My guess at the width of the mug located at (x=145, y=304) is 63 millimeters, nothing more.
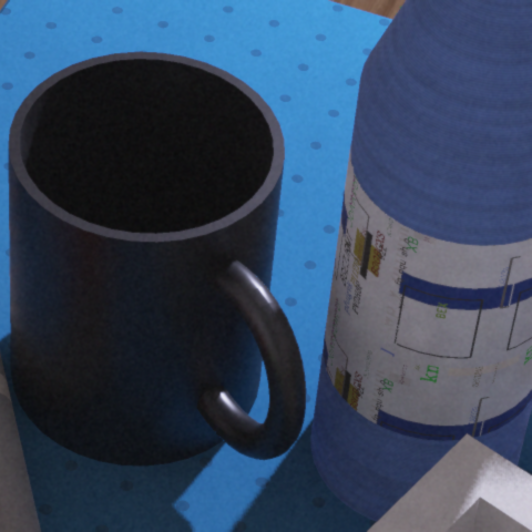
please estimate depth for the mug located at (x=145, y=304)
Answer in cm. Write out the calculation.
True size ≈ 7.3 cm
Endpoints: (10, 266), (274, 251)
Apparent size = √((274 − 10)² + (266 − 251)²) = 264 px
Focal length ≈ 2270 px
Distance from the camera = focal length × true size / apparent size = 2270 × 7.3 / 264 = 62.8 cm
